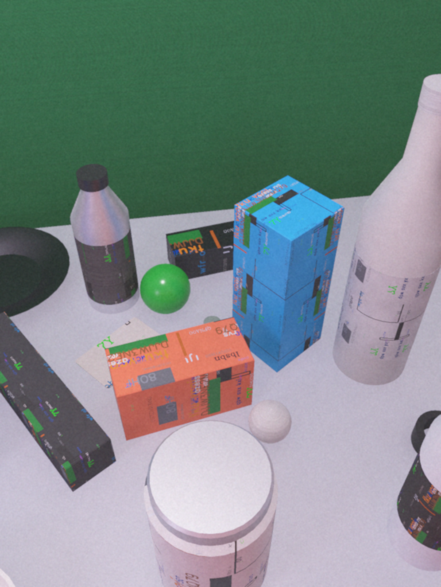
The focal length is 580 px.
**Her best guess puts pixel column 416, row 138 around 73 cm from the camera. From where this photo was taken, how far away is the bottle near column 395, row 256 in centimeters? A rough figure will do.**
47

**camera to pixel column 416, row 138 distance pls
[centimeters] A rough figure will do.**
43

